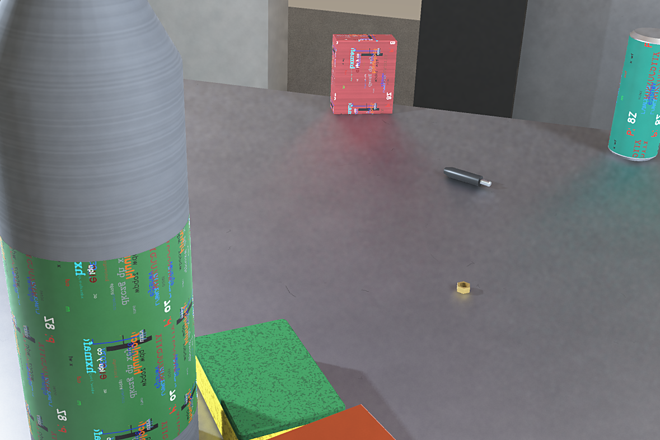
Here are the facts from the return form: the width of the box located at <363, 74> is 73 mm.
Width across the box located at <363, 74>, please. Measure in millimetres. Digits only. 73
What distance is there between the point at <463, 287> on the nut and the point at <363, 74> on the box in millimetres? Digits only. 401
